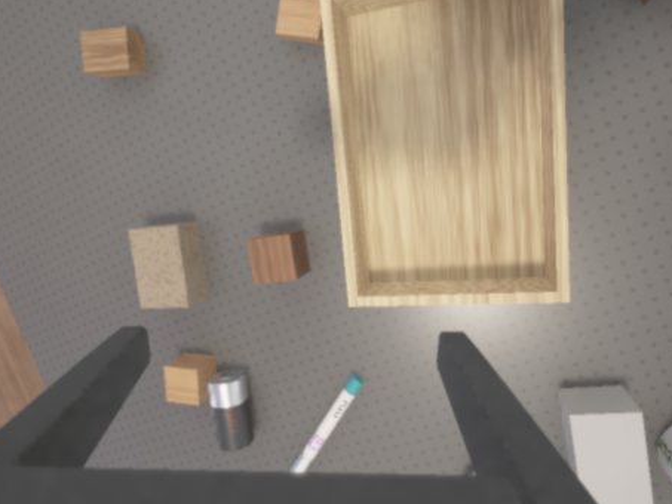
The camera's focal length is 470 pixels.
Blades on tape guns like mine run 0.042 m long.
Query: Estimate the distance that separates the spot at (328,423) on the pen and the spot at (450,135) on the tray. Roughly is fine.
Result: 0.25 m
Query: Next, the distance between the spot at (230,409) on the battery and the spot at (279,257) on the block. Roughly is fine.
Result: 0.14 m
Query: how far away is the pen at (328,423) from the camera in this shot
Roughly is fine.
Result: 0.39 m
